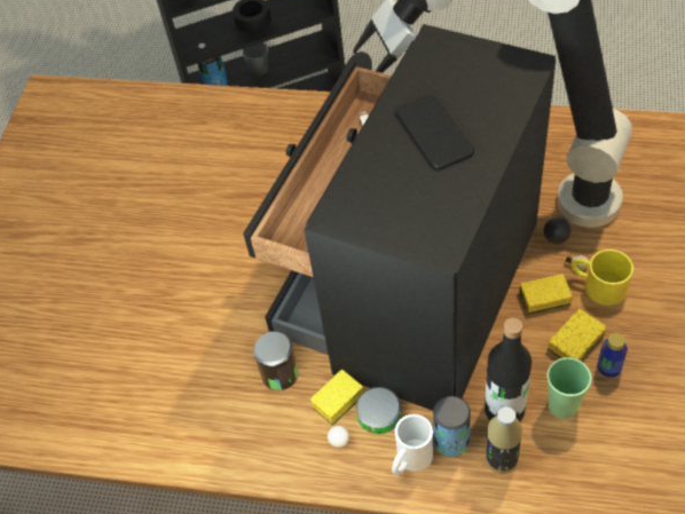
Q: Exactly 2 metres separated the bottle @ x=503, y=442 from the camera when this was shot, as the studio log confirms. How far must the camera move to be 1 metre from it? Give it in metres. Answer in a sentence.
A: It works out to 1 metre.
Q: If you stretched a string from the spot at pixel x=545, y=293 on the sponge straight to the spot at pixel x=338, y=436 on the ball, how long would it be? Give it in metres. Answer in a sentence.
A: It comes to 0.6 metres.
